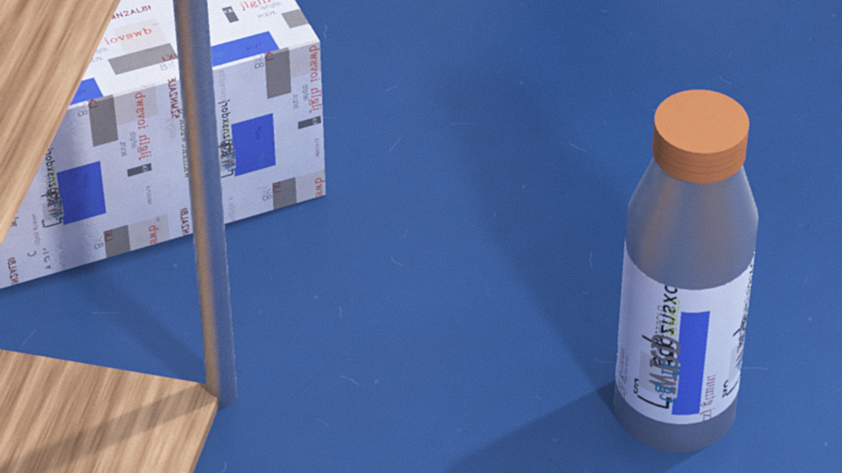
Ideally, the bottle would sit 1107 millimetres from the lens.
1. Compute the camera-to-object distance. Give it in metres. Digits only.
0.866
